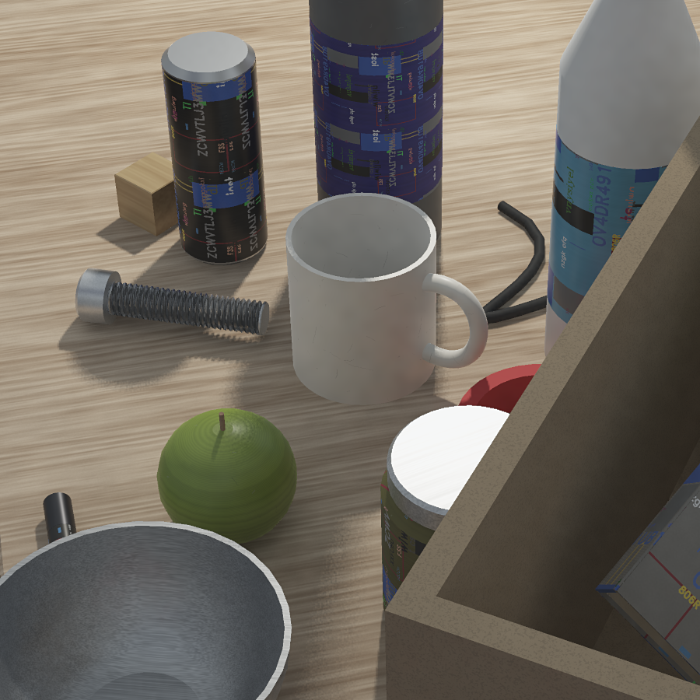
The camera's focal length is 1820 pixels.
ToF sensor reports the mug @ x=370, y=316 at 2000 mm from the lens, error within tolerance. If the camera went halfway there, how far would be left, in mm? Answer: 1000 mm
